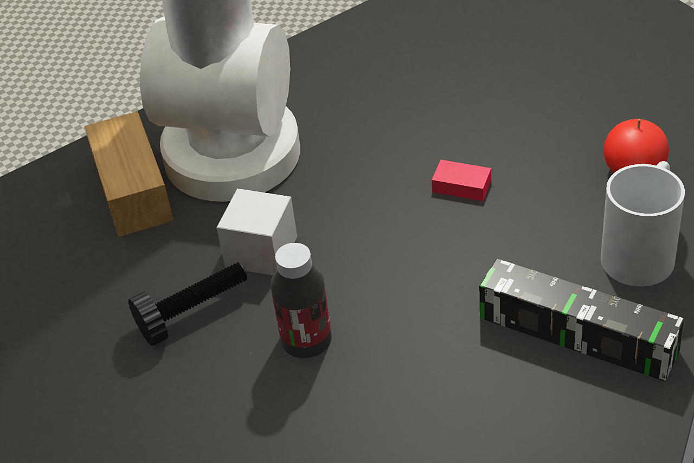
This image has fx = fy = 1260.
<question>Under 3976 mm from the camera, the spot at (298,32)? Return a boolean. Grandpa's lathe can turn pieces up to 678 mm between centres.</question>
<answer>true</answer>
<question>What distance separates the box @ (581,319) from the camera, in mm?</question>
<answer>1075 mm.</answer>
